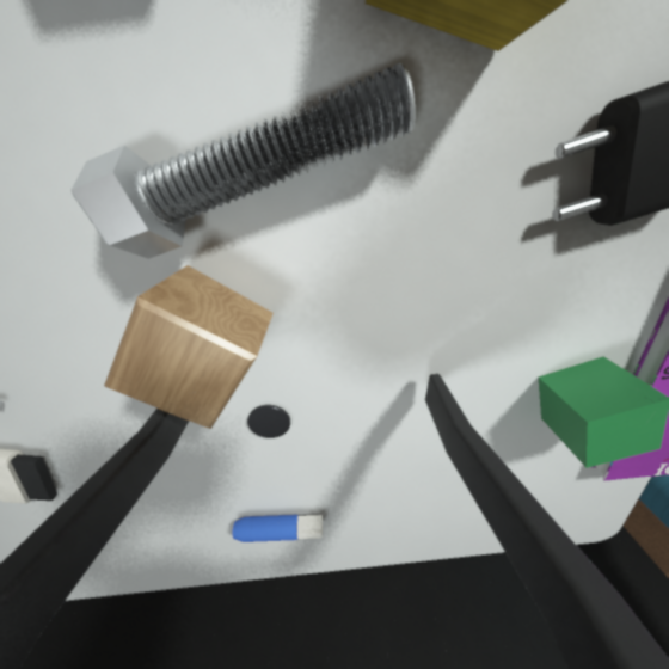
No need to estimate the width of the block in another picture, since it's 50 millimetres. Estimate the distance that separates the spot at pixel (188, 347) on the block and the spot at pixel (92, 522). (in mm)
53 millimetres.
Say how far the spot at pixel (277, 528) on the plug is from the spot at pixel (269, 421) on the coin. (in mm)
80 millimetres.
